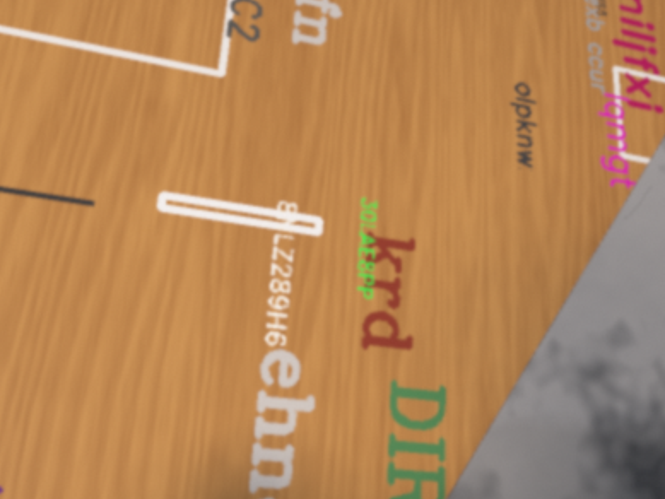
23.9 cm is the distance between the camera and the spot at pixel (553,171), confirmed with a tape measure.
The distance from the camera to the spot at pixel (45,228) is 19.6 cm.
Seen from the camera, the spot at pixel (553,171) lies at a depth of 23.9 cm.
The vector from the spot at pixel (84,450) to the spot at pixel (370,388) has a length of 6.9 cm.
